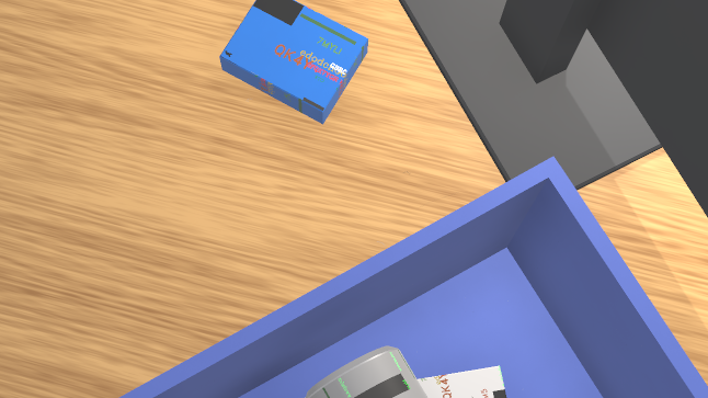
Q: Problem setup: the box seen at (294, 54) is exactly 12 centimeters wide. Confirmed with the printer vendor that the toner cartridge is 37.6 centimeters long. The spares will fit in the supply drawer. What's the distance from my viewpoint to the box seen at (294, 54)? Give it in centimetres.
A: 113.9
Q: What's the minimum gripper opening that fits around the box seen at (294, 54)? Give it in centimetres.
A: 12
